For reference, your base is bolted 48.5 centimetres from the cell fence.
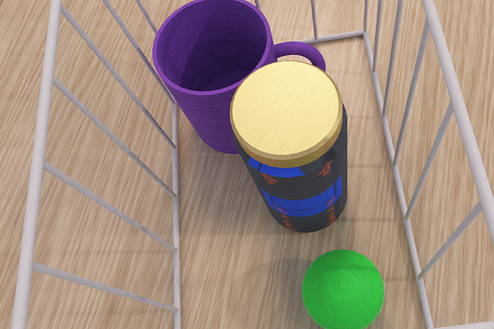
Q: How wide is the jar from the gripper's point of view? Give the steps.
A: Distance from the camera ≈ 26.1 cm
Opposite edges: (240, 156), (347, 137)
Apparent span = sqrt((347 - 240)^2 + (156 - 137)^2) = 109 px
Focal length ≈ 470 px
True span = distance from the camera * apparent span / focal length = 26.1 * 109 / 470 = 6.1 cm
